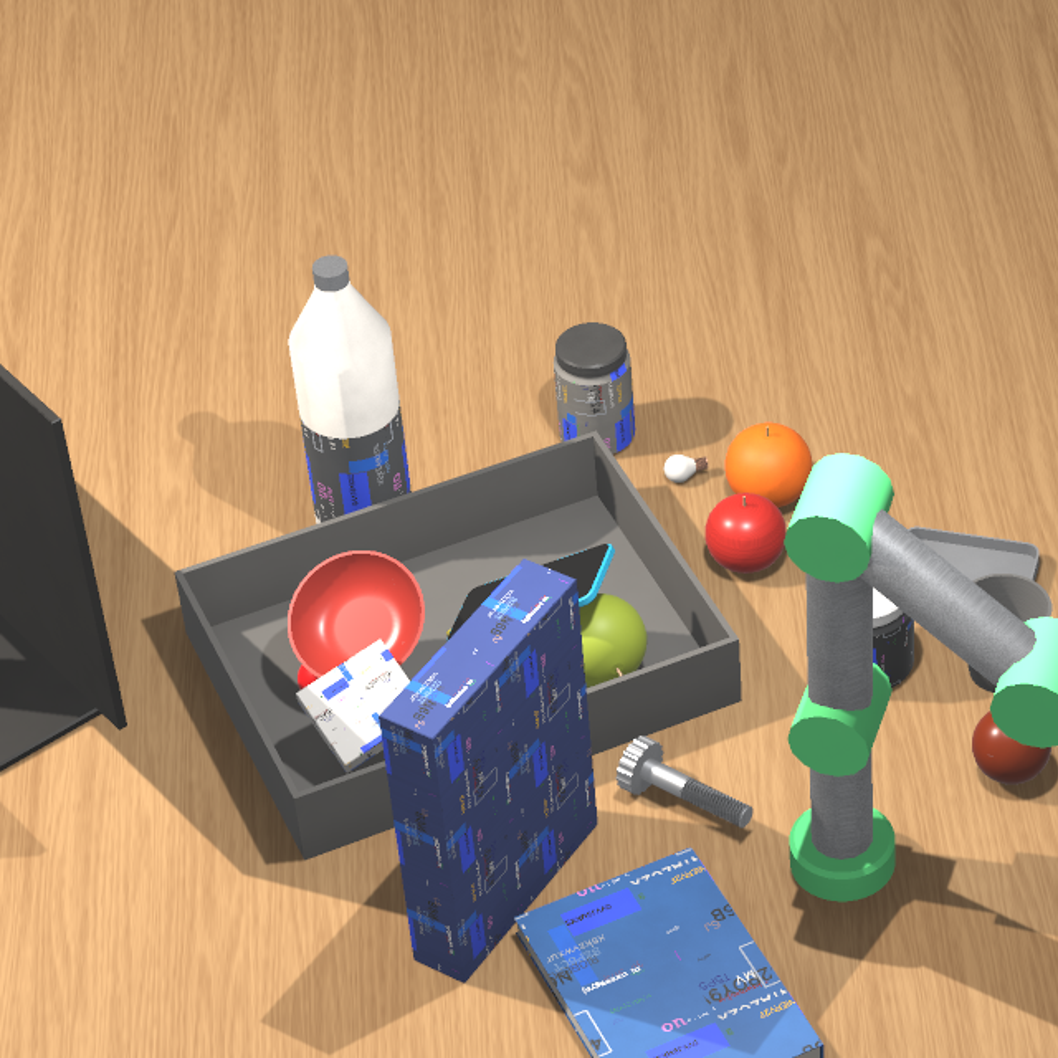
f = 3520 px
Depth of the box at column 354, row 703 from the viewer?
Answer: 2.94 m
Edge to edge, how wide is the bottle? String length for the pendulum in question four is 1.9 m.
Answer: 0.09 m
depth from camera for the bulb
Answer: 3.22 m
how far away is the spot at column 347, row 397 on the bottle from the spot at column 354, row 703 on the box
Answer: 0.27 m
